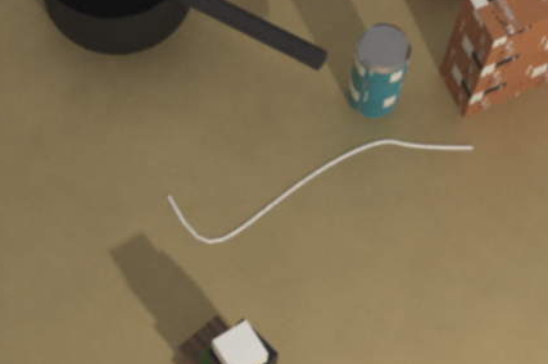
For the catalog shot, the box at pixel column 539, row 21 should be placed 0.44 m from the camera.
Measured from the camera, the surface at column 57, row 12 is 1.63 m away.
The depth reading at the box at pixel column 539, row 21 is 1.49 m.
